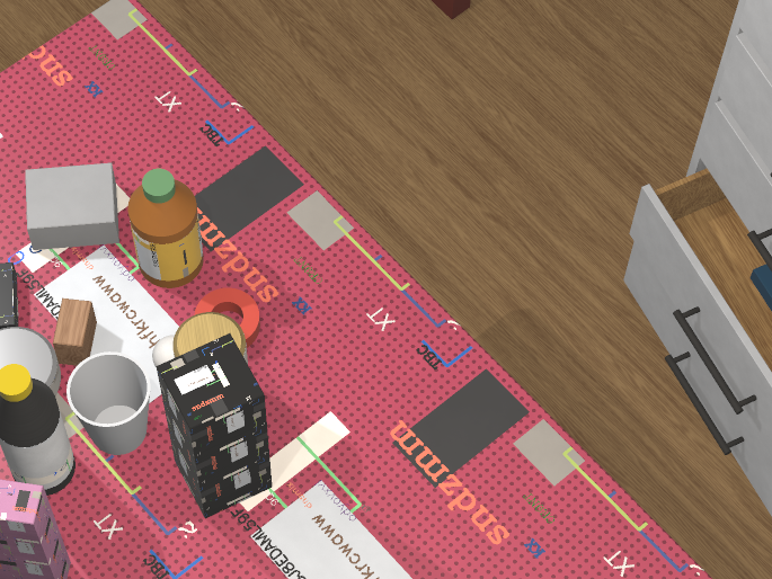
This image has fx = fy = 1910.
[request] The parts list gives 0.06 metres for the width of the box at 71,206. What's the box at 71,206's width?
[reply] 0.06 metres.
